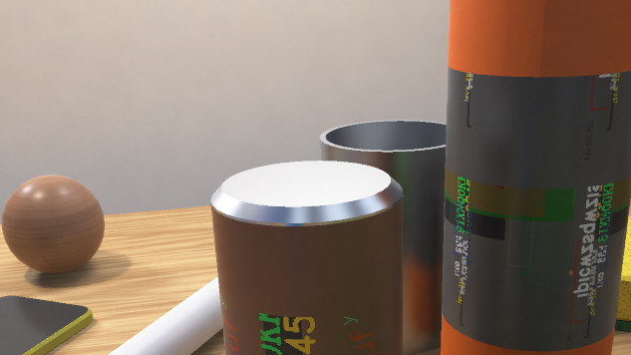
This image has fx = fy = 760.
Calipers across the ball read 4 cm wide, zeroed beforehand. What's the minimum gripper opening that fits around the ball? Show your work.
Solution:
Actual span = 4.0 cm (as stated)
Answer: 4.0 cm
